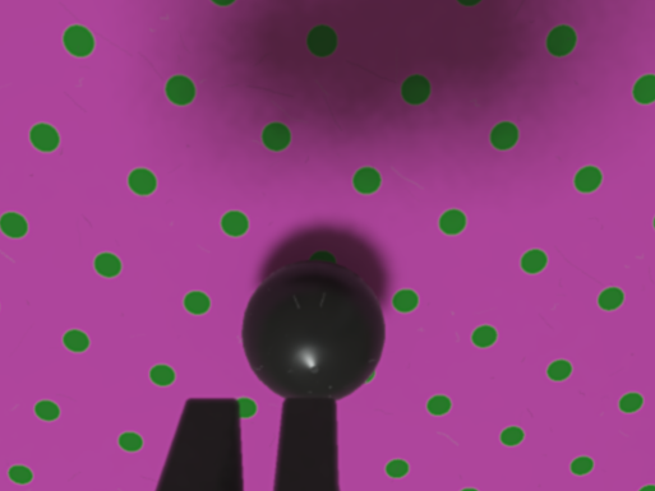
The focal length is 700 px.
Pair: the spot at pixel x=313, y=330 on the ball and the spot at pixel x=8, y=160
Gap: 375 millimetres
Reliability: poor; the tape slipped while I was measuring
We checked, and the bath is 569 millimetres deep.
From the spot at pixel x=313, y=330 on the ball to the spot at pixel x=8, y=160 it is 105 millimetres.
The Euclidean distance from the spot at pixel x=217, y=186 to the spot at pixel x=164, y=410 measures 84 millimetres.
